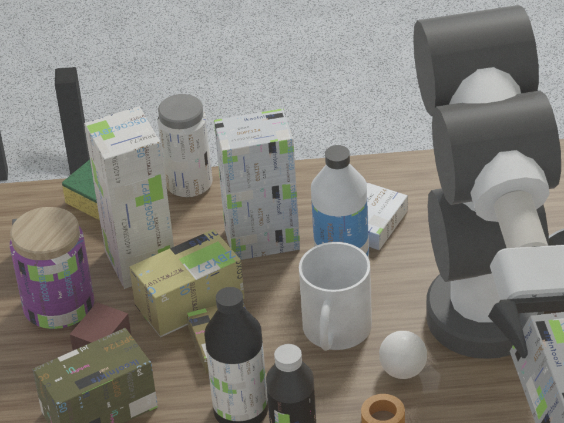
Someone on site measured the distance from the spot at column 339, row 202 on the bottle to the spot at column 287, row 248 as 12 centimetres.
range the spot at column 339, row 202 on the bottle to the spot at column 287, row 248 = 12 centimetres.
